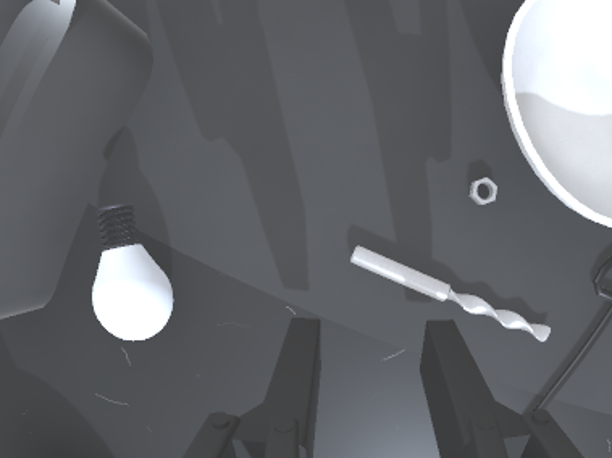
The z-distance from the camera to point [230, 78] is 160 mm.
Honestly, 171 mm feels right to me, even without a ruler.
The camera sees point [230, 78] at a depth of 160 mm.
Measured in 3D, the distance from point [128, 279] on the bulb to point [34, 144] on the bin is 63 mm.
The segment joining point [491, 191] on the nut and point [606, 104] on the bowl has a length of 72 mm.
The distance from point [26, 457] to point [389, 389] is 249 mm.
